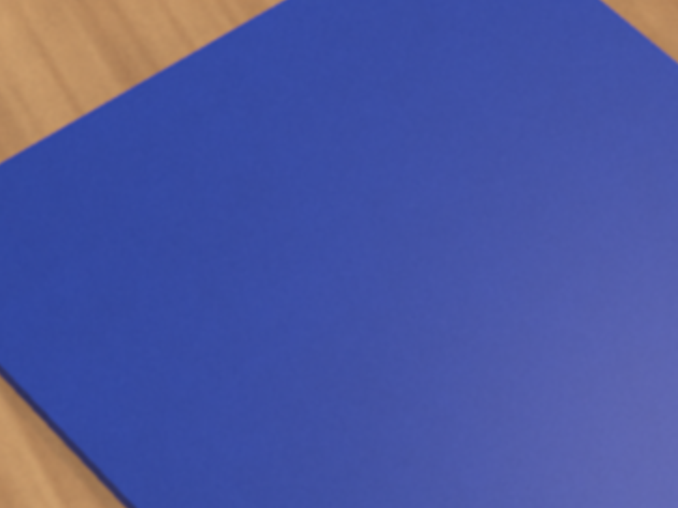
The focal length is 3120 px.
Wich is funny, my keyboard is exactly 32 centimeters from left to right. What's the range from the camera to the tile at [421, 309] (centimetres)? 41.8 centimeters
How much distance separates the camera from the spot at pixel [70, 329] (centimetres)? 41.7 centimeters
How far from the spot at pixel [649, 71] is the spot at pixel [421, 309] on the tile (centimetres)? 5.4 centimeters
